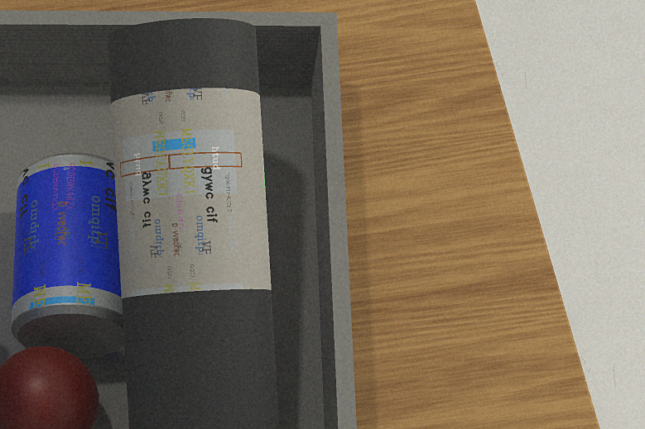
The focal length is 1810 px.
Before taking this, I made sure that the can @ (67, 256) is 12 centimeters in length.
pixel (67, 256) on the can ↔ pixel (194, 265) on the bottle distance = 9.2 centimeters.
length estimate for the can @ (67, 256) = 12 centimeters.
